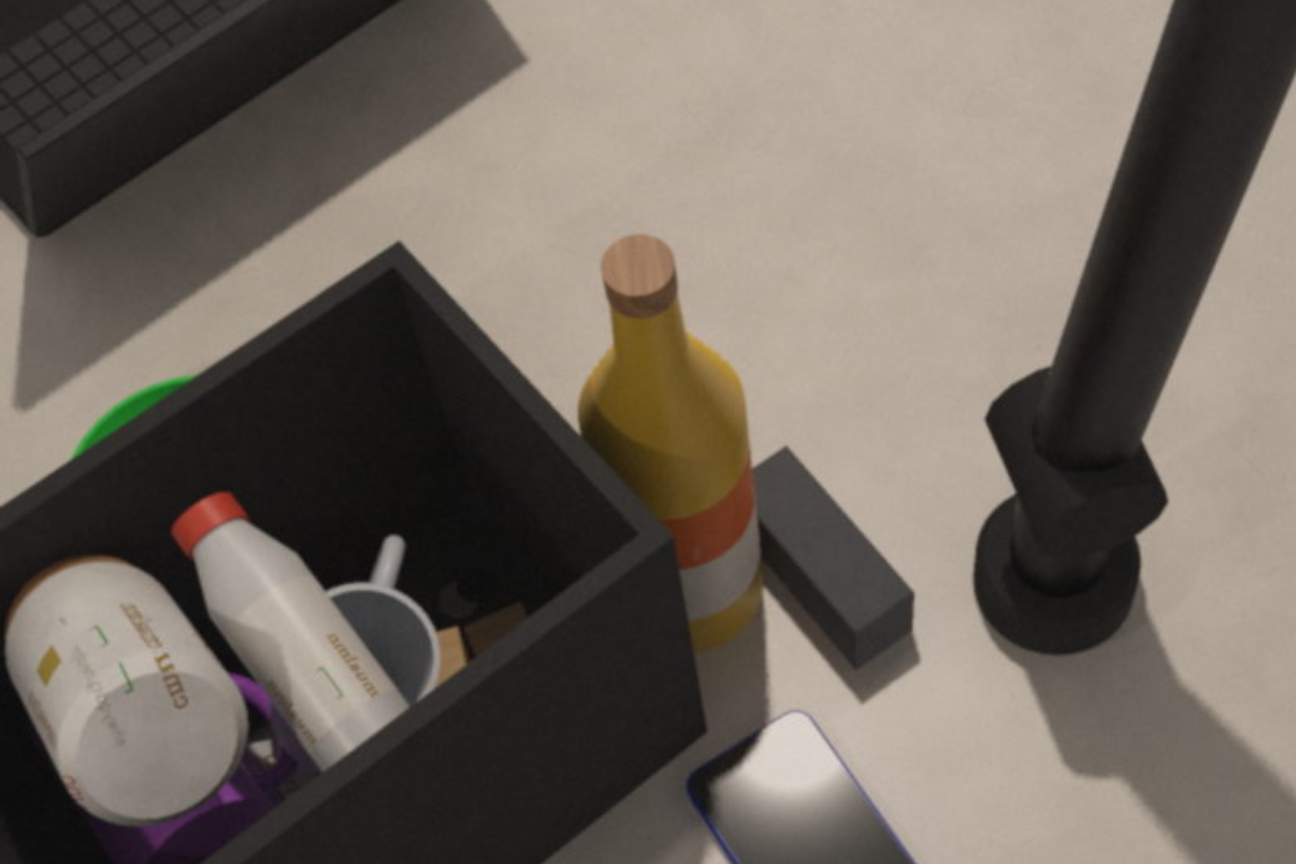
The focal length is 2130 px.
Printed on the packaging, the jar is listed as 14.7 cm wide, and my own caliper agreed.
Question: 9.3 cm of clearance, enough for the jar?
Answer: Nope.

